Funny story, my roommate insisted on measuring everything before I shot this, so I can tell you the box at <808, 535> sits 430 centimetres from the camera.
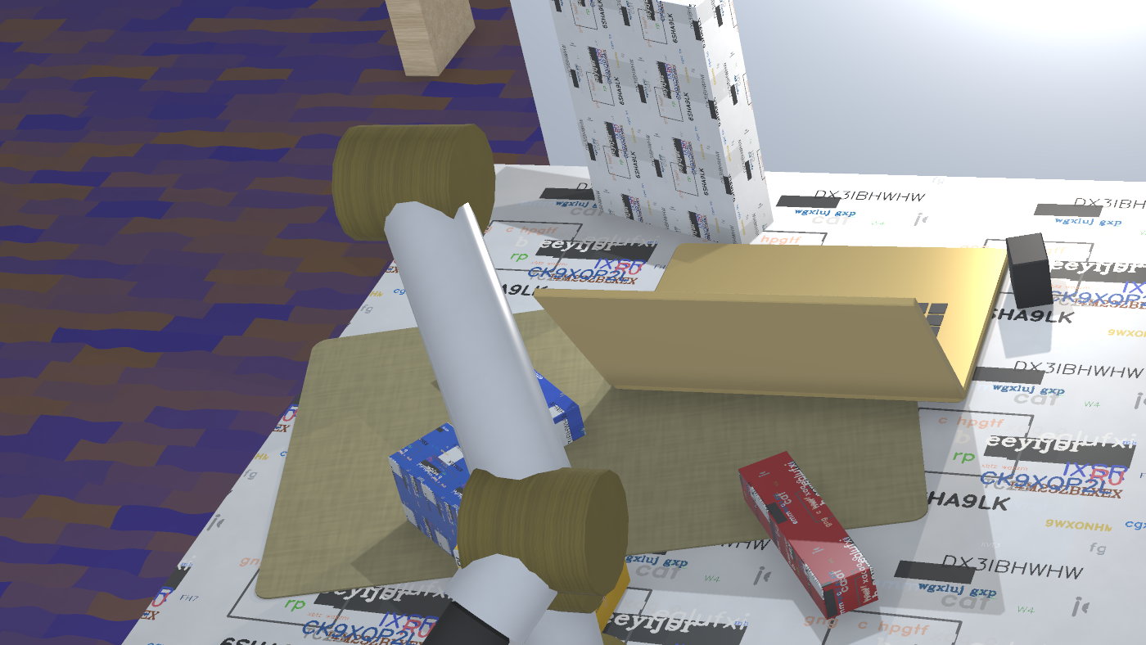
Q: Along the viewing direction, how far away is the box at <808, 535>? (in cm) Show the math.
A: Distance from the camera = 430.0 cm (given)
There's nothing to calculate: the depth is 430.0 cm.
